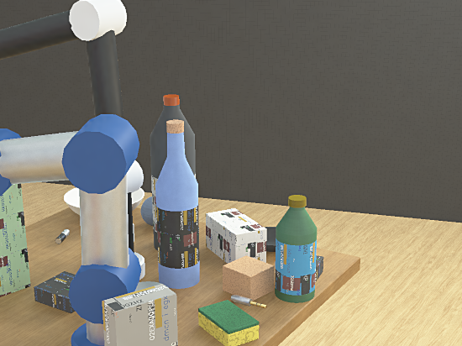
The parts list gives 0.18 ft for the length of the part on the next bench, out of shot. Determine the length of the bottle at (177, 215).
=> 1 ft
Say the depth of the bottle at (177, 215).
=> 4.6 ft
